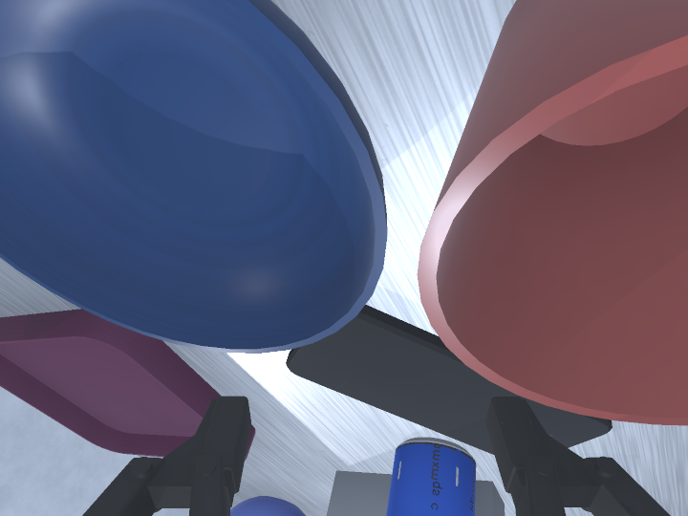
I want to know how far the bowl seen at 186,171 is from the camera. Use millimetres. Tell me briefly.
Somewhere near 175 mm.

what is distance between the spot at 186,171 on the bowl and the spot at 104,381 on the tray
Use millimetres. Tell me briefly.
~242 mm

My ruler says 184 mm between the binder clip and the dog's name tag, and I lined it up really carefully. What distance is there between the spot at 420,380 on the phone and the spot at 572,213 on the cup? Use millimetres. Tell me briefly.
Approximately 141 mm.

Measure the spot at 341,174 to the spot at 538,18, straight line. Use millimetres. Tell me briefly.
77 mm or so.

